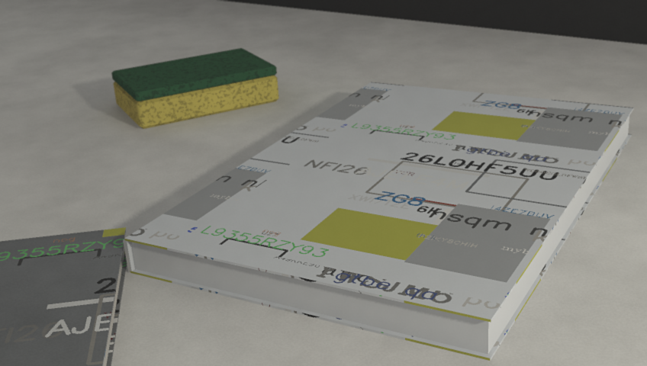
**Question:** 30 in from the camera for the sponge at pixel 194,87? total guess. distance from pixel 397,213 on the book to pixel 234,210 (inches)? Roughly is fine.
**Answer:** 3

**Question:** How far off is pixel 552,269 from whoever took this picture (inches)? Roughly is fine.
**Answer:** 14

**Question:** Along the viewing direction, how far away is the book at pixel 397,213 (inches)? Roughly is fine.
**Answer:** 15

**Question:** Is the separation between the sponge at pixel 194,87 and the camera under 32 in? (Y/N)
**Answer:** Y

